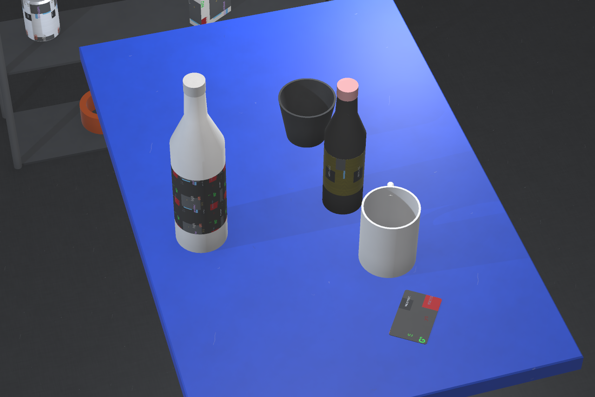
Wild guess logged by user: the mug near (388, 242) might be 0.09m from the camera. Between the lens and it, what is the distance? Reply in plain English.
Approximately 2.17m.
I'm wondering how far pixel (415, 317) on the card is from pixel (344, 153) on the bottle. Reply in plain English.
Just about 0.25m.
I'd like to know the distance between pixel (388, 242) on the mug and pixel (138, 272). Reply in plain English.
Somewhere around 1.21m.
